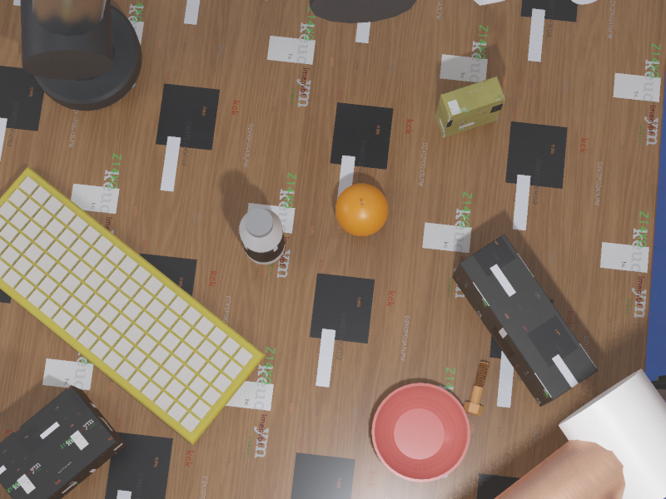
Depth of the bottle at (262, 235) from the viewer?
~1.45m
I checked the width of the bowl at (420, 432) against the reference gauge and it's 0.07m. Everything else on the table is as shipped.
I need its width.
0.07m
